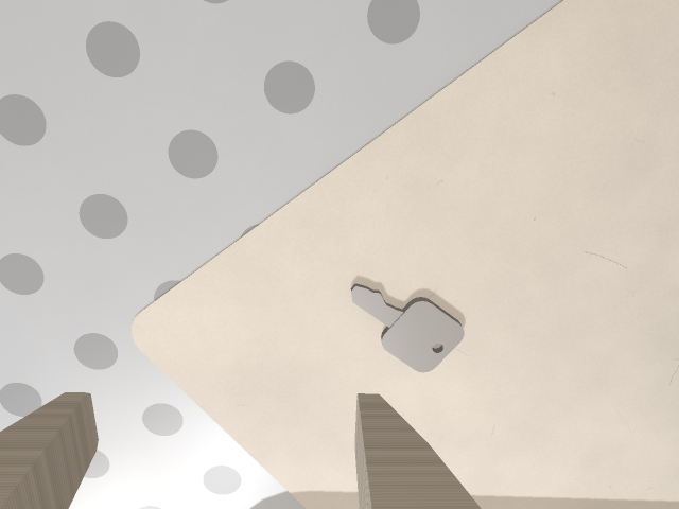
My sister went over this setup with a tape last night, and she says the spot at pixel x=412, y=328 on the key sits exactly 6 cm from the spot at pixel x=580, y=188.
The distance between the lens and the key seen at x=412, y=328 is 16 cm.
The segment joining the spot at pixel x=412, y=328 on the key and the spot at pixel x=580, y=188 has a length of 6 cm.
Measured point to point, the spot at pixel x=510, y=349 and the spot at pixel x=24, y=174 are 14 cm apart.
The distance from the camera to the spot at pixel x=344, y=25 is 13 cm.
